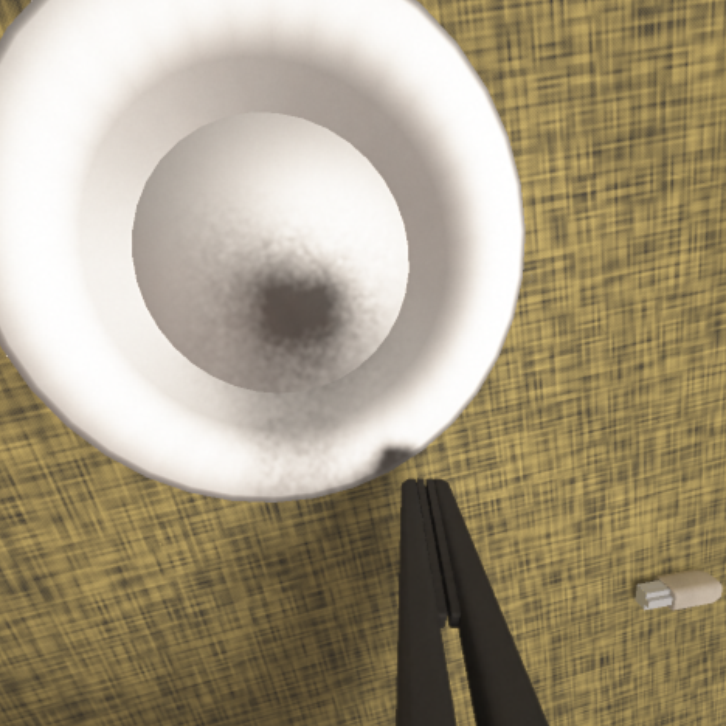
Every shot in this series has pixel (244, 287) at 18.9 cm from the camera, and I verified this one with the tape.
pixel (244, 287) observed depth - 18.9 cm.
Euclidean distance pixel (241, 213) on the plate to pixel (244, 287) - 3.7 cm.
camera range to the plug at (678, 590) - 25.7 cm.
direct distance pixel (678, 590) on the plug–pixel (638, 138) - 30.9 cm.
